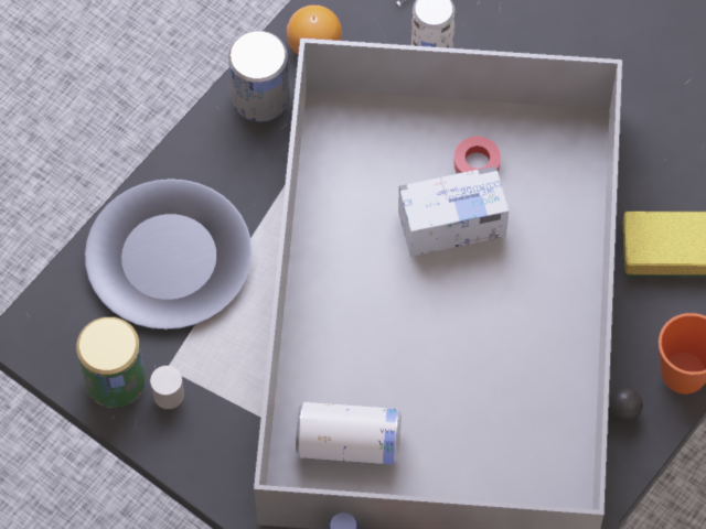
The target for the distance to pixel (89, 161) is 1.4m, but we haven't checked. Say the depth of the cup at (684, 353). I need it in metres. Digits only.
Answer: 3.14
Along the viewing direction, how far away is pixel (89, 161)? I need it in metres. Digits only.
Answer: 4.21
